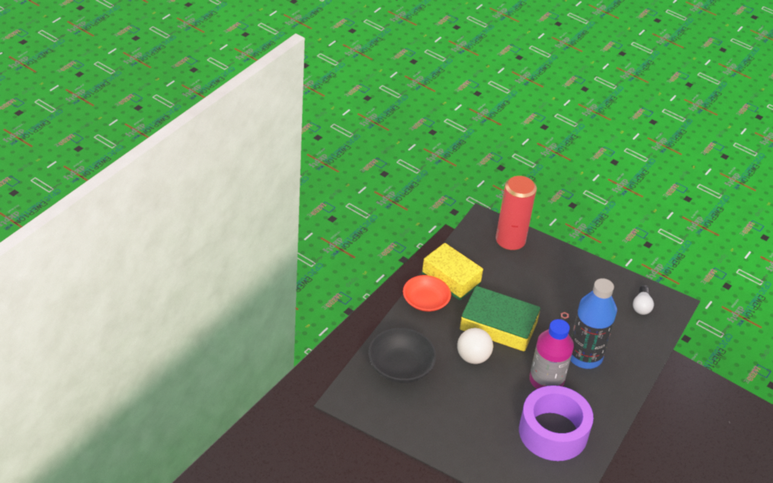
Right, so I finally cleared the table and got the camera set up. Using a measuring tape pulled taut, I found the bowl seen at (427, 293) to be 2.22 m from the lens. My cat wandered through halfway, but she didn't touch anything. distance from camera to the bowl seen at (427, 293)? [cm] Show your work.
Distance = 222.0 cm, as given
There's nothing to calculate: the depth is 222.0 cm.
